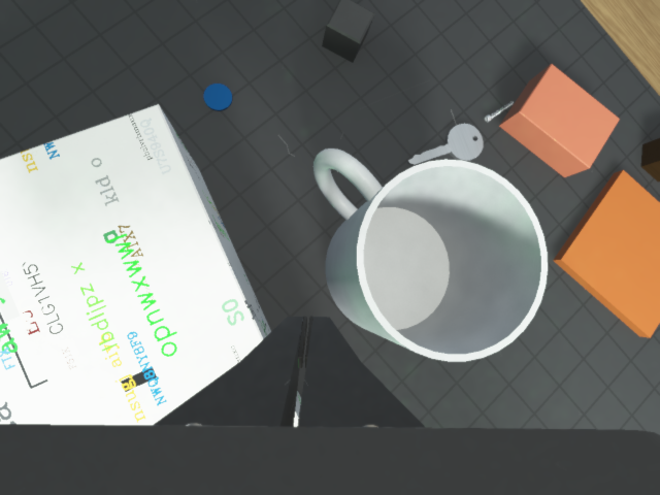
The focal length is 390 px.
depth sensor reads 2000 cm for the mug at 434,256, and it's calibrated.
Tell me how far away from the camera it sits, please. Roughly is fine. It looks closer to 27 cm, so I'd double-check that 2000 cm.
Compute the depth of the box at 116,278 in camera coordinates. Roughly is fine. 15 cm or so.
